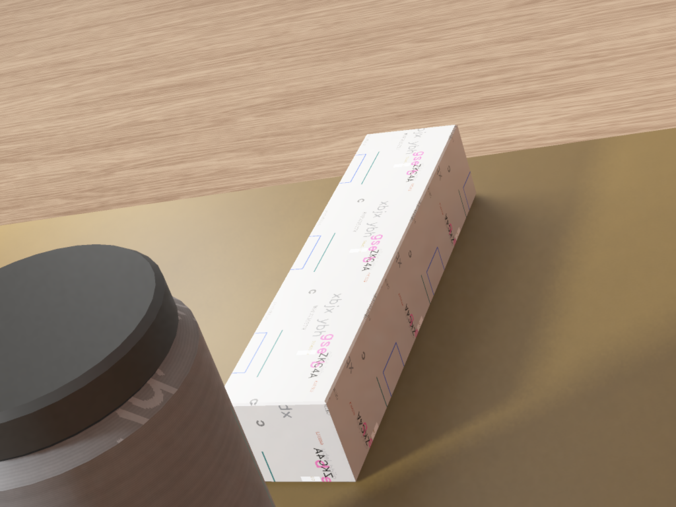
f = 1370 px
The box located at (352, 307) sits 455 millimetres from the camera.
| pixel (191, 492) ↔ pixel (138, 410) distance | 26 millimetres |
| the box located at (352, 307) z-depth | 455 millimetres |
